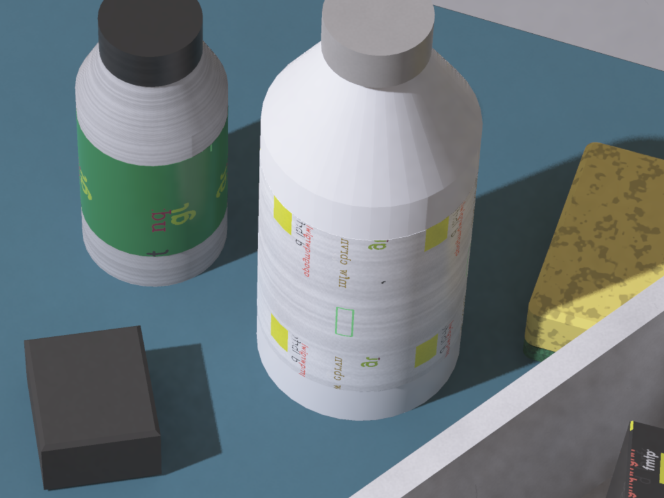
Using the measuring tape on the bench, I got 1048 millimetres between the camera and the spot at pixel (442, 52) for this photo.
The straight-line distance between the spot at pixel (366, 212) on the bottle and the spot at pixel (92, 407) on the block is 109 millimetres.
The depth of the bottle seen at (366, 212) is 880 millimetres.
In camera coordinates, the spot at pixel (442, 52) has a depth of 1048 millimetres.
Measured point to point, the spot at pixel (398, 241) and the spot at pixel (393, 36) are 64 millimetres apart.
